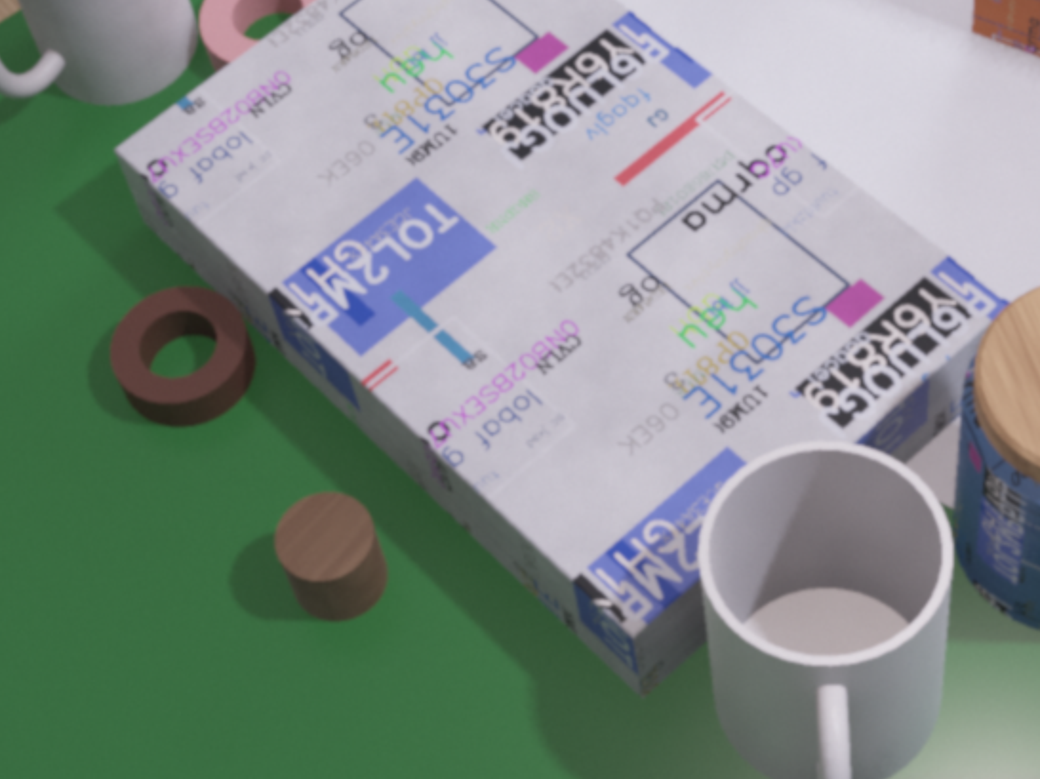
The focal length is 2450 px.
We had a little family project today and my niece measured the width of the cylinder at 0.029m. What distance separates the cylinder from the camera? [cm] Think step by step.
Actual size = 2.9 cm (your figure)
Endpoints: (286, 575), (376, 539)
Size in the image = √((376 − 286)² + (575 − 539)²) = 97 px
Depth = focal length × actual size ÷ size in the image = 2450 × 2.9 ÷ 97 = 73.2 cm
